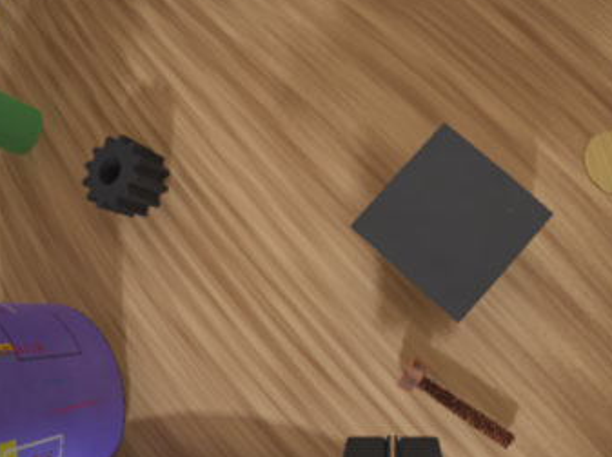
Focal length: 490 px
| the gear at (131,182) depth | 0.168 m |
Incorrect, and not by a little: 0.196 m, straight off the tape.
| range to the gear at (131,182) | 0.196 m |
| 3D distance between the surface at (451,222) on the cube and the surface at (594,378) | 0.088 m |
